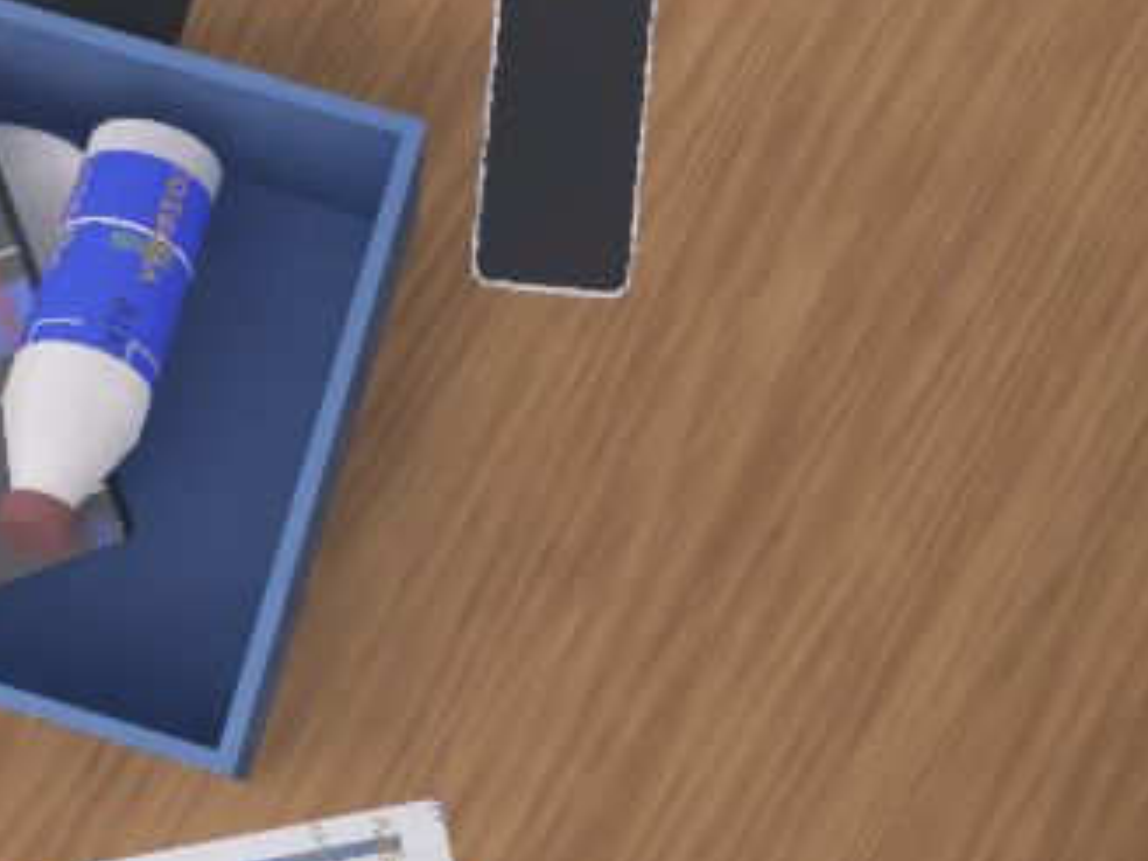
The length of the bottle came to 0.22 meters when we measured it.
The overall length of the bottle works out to 0.22 meters.
